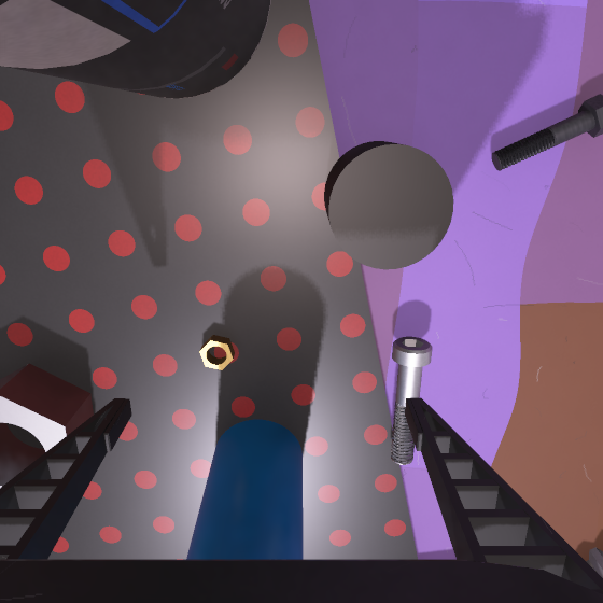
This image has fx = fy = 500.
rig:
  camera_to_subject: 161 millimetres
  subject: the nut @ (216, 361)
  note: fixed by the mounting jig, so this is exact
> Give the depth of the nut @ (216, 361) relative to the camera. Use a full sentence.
Along the camera's viewing axis, the nut @ (216, 361) is 161 millimetres out.
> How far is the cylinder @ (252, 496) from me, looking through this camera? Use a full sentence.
The cylinder @ (252, 496) is at a depth of 135 millimetres.
